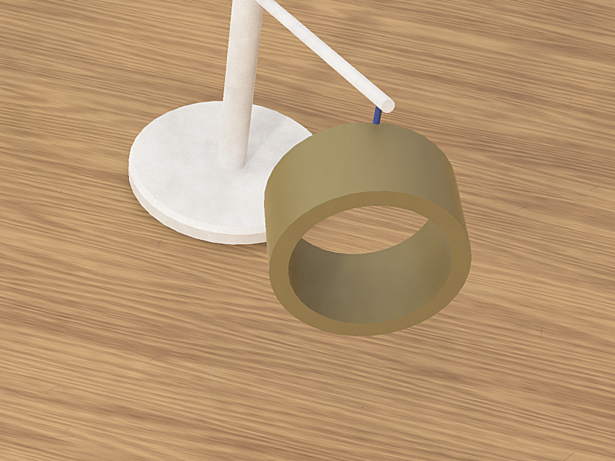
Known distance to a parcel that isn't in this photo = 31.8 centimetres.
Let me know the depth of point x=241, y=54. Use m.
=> It's 0.838 m away.
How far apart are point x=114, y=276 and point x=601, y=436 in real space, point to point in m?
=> I get 0.284 m.
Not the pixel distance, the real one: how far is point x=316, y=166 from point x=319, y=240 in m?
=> About 0.214 m, straight-line.
